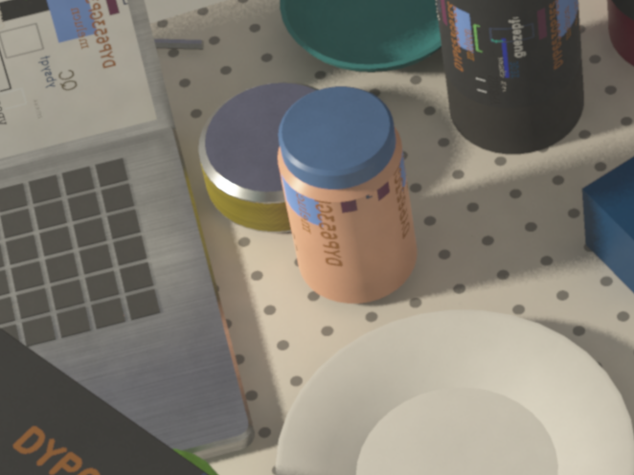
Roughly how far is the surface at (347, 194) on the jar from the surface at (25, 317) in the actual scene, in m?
About 0.2m

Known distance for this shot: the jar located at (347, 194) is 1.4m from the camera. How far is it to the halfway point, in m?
0.7m

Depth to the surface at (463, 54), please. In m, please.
About 1.474m

